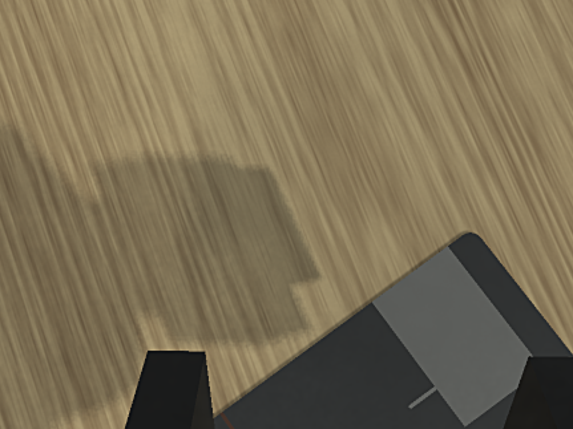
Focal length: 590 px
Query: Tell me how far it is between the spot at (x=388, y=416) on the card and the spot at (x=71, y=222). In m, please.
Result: 0.097m.
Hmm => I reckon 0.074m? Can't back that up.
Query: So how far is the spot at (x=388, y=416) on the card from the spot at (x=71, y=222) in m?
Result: 0.097m.
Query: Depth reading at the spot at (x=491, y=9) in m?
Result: 0.161m.
